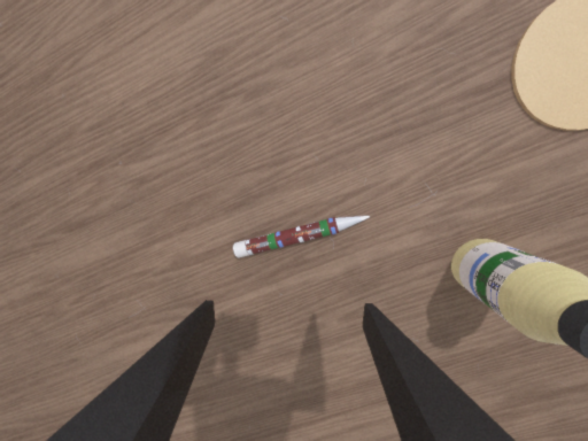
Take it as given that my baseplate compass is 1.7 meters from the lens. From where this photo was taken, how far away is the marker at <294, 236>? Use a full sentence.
The z-distance from the camera to the marker at <294, 236> is 0.244 meters.
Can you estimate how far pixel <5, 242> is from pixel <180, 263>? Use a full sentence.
In the real scene, pixel <180, 263> and pixel <5, 242> are separated by 0.218 meters, point to point.
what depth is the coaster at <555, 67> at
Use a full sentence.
The distance between the lens and the coaster at <555, 67> is 0.207 meters.
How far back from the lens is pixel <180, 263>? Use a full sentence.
Pixel <180, 263> has a depth from the camera of 0.28 meters.
